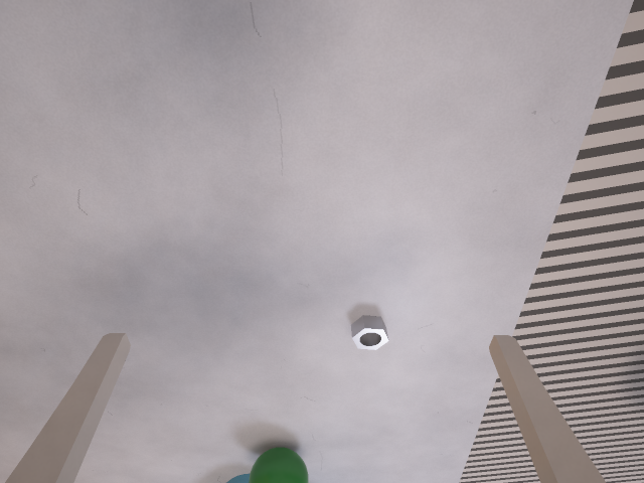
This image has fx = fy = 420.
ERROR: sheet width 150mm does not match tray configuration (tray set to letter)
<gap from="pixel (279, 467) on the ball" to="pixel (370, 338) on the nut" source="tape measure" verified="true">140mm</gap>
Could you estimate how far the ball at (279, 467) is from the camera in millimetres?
310mm

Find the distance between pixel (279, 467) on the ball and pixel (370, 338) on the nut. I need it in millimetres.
140mm

